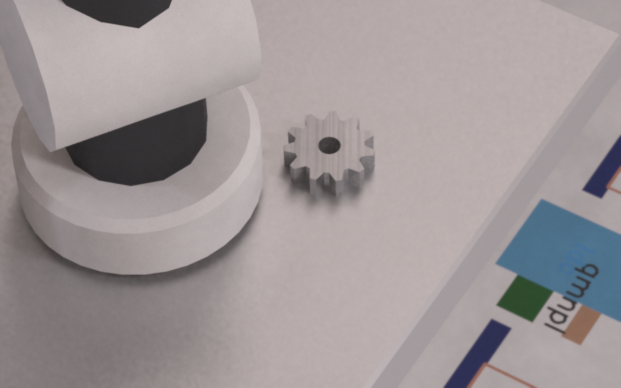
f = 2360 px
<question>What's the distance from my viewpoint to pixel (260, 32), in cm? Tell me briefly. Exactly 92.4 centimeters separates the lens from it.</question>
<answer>92.4 cm from the camera.</answer>
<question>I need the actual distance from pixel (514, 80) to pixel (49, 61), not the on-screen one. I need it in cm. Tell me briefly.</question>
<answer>Straight line: 21.2 cm.</answer>
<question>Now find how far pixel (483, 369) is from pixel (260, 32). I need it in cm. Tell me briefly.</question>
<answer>63.1 cm</answer>
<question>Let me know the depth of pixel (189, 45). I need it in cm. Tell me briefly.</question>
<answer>Depth: 78.4 cm.</answer>
